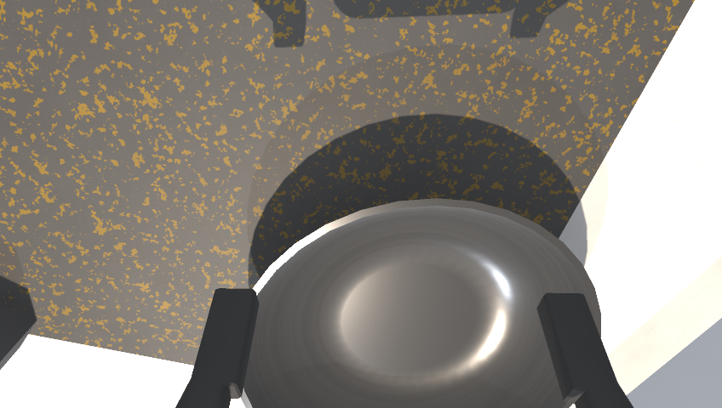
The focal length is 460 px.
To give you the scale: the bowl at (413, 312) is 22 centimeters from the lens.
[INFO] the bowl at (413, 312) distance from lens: 22 centimeters
